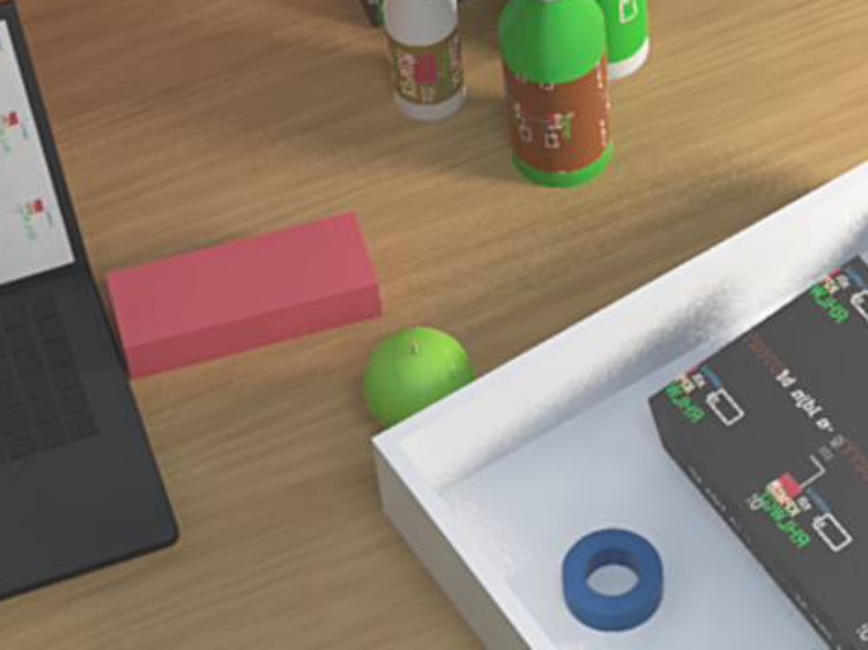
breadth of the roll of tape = 6 centimetres
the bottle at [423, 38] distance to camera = 210 centimetres
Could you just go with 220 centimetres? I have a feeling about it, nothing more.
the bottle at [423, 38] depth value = 210 centimetres
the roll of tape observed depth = 190 centimetres
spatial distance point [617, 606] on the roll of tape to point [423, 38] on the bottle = 40 centimetres
